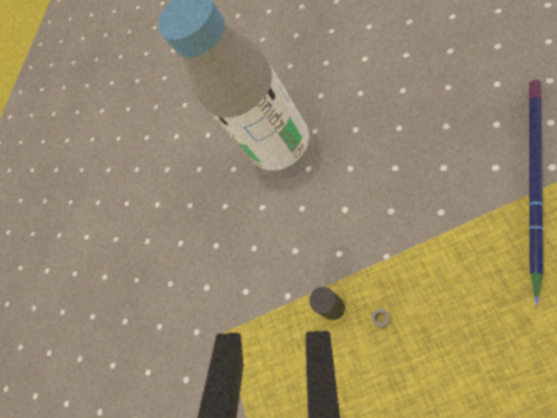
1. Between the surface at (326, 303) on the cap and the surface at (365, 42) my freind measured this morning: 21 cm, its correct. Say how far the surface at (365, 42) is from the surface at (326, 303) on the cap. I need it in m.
0.21
